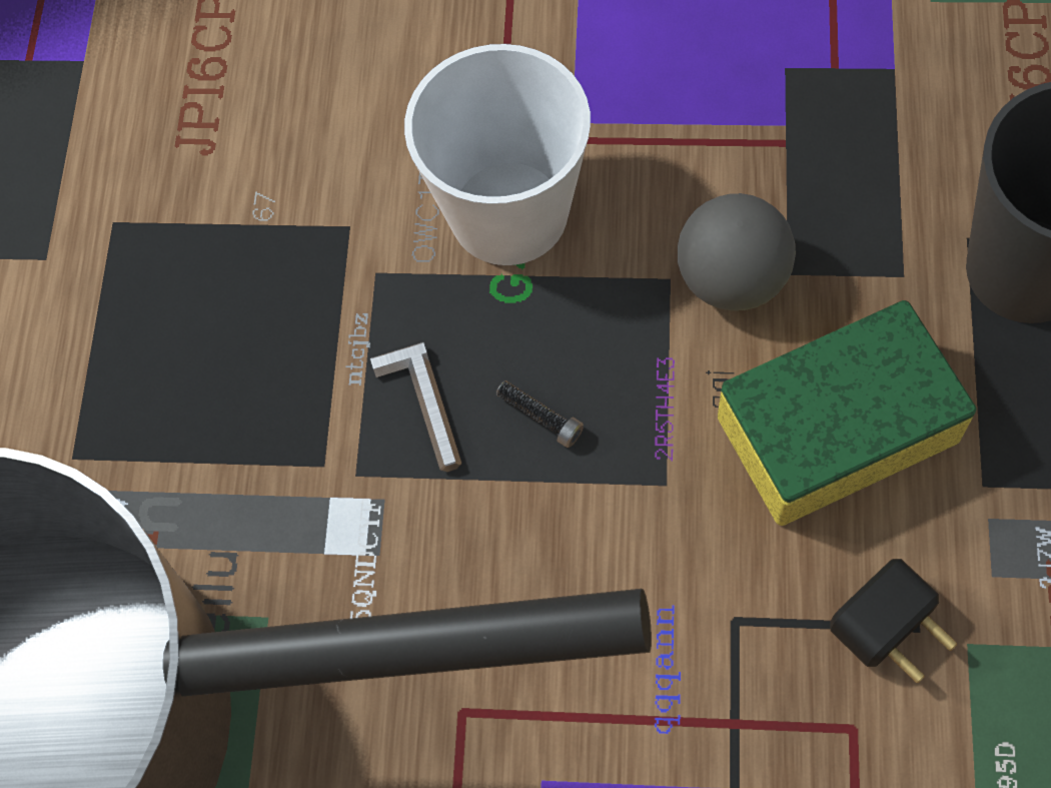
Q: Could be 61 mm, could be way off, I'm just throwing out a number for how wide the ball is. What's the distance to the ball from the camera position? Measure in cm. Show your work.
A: Physical size ≈ 4.9 cm
Edges: (678, 251), (795, 251)
Size in the image = 795 − 678 = 117 px
Focal length ≈ 1600 px
Depth = focal length × physical size / size in the image = 1600 × 4.9 / 117 = 67.0 cm
